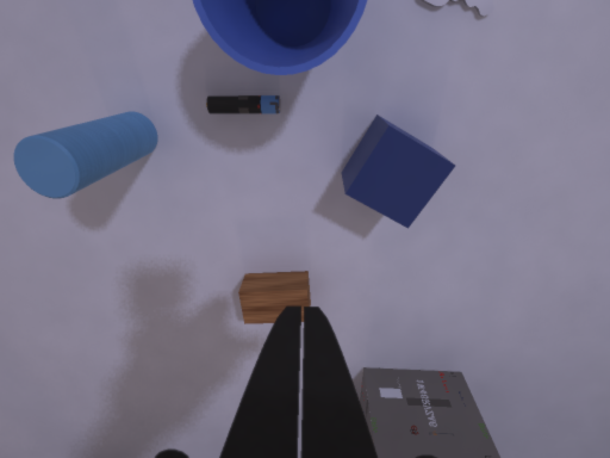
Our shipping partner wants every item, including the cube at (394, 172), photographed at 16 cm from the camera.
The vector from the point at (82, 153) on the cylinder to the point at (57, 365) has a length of 26.7 cm.
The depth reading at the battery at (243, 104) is 20.9 cm.
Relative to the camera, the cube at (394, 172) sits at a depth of 19 cm.
